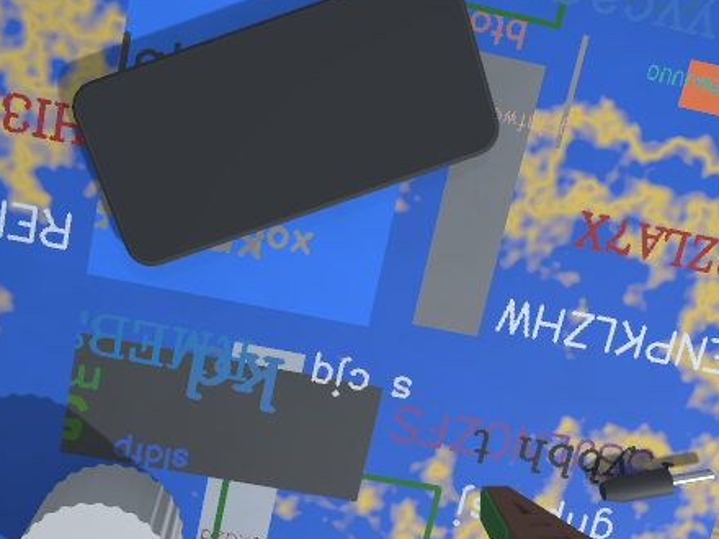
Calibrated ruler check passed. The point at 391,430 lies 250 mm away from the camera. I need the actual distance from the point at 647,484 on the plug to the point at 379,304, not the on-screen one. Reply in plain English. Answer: Straight line: 107 mm.
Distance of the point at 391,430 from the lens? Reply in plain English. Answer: No need to estimate: it's 250 mm.
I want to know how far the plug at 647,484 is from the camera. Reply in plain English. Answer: The camera is 255 mm from the plug at 647,484.
